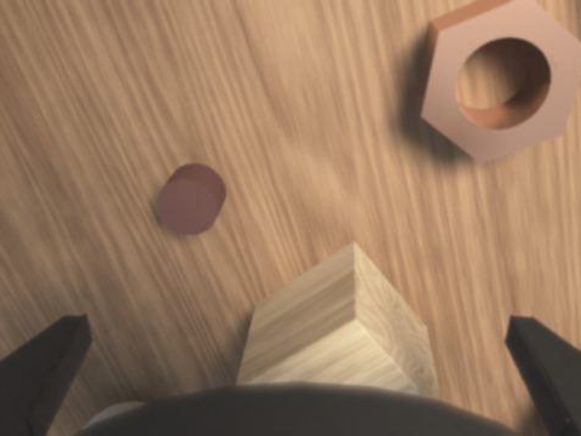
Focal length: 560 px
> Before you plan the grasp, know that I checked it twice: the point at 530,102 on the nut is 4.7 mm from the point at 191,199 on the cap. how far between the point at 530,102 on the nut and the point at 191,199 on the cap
Roughly 103 mm. The 4.7 mm figure must have the wrong number or unit.
